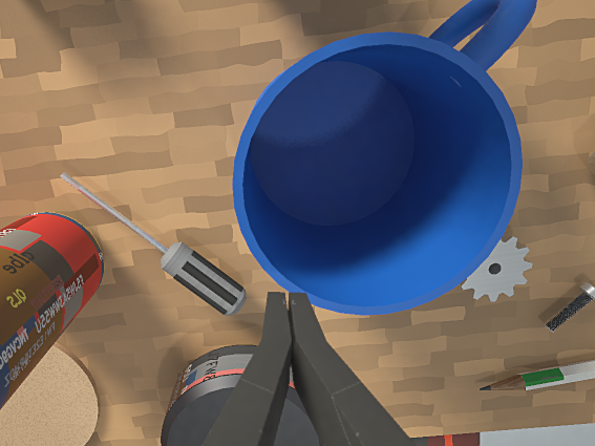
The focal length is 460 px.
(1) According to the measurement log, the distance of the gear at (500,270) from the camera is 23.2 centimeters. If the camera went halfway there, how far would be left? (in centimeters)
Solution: 11.6 centimeters
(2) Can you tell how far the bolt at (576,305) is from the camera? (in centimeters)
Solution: 24.8 centimeters
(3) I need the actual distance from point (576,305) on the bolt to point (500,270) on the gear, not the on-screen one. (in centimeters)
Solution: 5 centimeters
